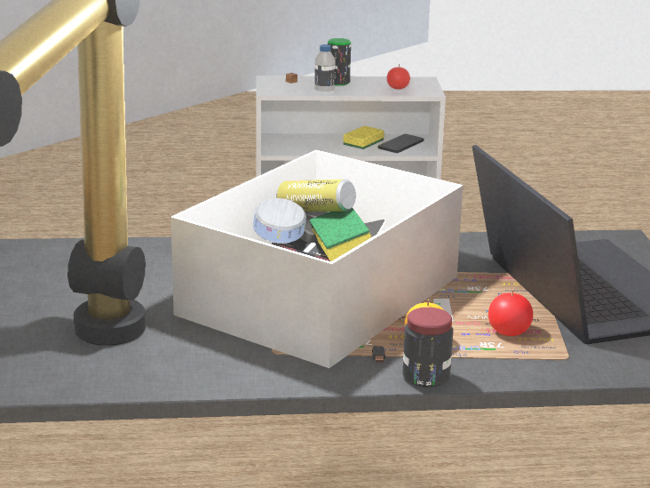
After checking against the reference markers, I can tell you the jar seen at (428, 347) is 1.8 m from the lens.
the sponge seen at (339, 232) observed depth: 2.03 m
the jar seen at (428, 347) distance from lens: 1.8 m
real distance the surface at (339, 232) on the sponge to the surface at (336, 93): 1.49 m
